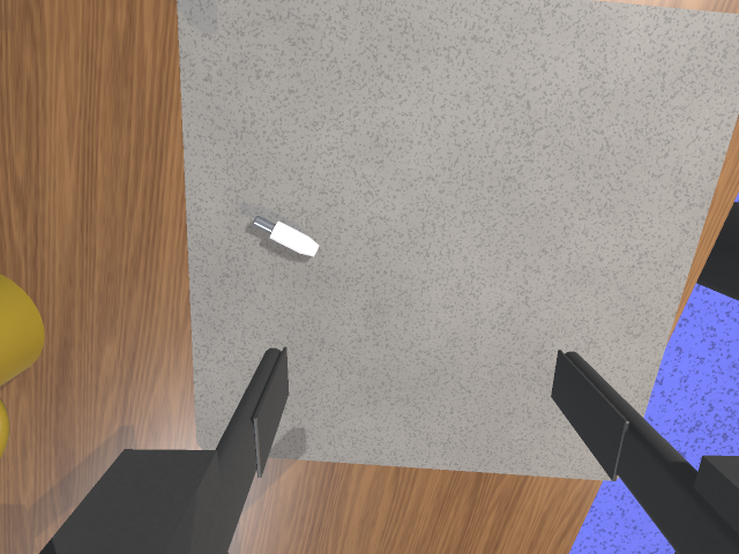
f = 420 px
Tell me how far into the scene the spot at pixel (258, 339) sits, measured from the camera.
0.243 m.
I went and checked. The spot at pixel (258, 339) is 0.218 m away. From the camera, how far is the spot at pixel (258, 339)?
0.218 m.
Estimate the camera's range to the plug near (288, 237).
0.193 m.
